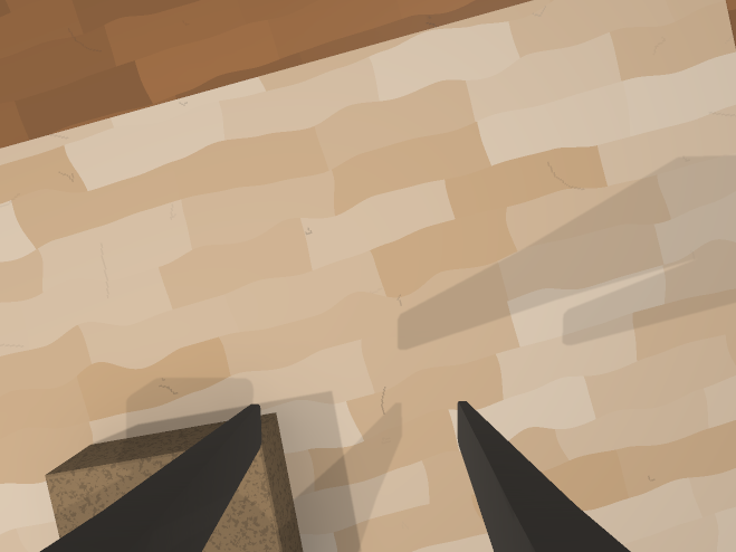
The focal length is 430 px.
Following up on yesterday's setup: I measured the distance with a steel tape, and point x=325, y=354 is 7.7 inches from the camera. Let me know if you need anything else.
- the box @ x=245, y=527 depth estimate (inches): 6.7
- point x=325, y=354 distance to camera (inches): 7.7
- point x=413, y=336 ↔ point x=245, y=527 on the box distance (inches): 4
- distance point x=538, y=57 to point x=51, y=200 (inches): 8.7
